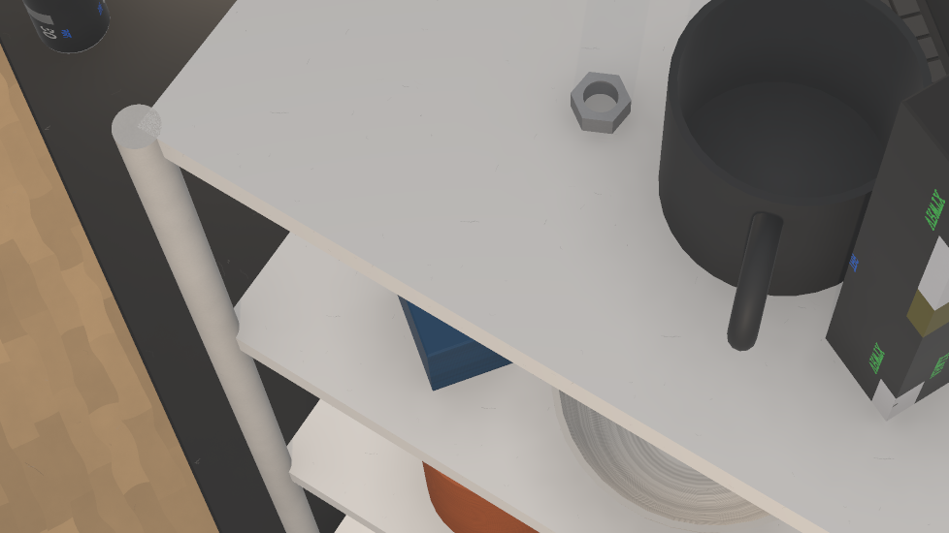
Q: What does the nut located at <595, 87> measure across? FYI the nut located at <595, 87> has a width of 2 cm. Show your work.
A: True size ≈ 2.0 cm (as stated)
So the width is 2.0 cm.
